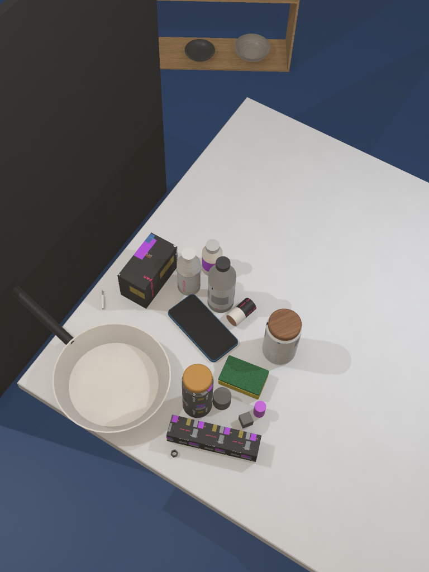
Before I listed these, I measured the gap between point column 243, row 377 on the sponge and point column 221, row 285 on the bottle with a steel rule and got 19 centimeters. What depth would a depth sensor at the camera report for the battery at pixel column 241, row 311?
159 centimeters

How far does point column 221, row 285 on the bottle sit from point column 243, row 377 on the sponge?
19 centimeters

